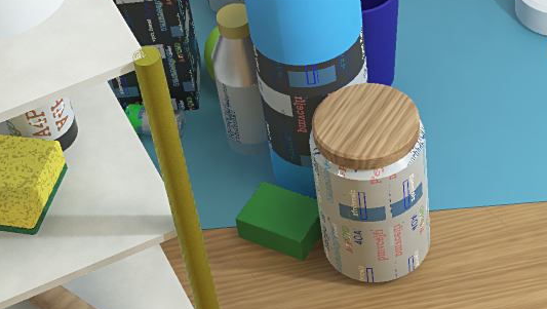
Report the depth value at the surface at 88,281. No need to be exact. Approx. 1.14 m
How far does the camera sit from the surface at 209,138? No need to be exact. Approx. 1.24 m
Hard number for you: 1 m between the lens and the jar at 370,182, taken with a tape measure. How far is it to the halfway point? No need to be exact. 0.5 m
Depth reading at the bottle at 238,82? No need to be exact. Approx. 1.14 m
